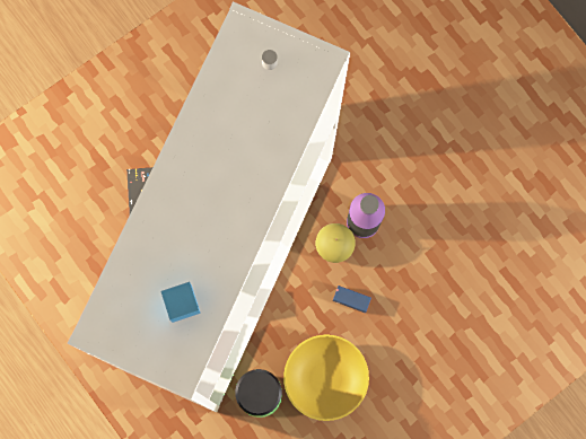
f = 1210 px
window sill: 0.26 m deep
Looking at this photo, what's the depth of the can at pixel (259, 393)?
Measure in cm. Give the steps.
True span ≈ 7.2 cm
Opposite edges: (235, 393), (280, 393)
Span in pixels = 280 - 235 = 45 px
Distance from the camera = focal length * true span / span in pixels = 1210 * 7.2 / 45 = 193.6 cm
